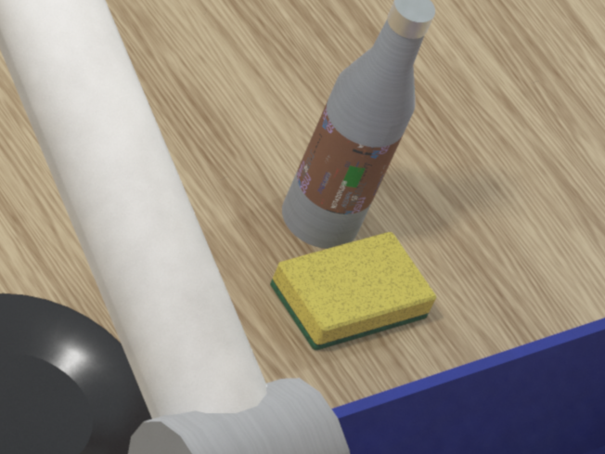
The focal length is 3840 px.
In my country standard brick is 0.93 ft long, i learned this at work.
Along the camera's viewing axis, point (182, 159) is 9.4 ft out.
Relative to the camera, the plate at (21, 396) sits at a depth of 8.7 ft.
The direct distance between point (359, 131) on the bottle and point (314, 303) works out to 0.4 ft.
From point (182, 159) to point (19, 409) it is 1 ft.
